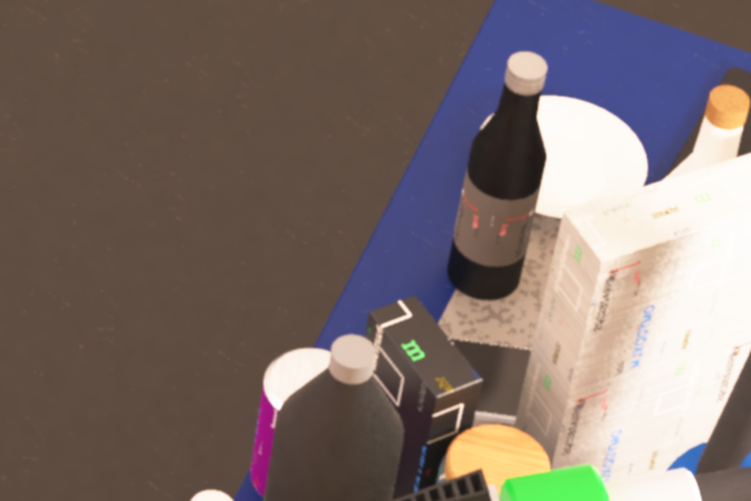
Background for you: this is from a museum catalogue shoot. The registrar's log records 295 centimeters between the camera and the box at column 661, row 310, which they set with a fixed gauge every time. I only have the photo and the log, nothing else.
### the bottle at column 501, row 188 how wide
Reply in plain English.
The width of the bottle at column 501, row 188 is 7 centimeters.

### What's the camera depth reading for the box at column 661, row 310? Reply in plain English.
The camera depth at the box at column 661, row 310 is 295 centimeters.

